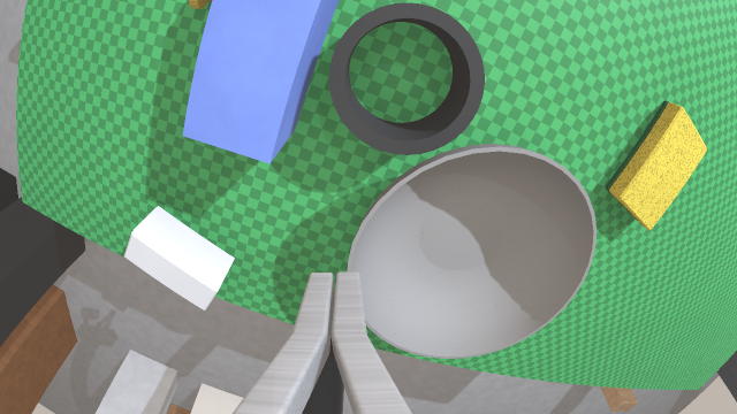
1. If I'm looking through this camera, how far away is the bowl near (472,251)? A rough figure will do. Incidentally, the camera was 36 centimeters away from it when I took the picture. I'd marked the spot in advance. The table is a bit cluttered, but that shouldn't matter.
36 centimeters
